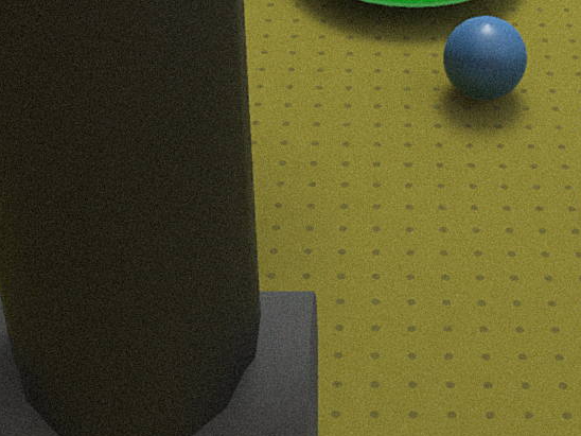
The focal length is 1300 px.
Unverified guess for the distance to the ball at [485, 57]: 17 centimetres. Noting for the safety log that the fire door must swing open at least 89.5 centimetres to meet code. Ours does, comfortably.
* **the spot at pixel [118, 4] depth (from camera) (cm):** 27.8
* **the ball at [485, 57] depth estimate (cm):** 77.4
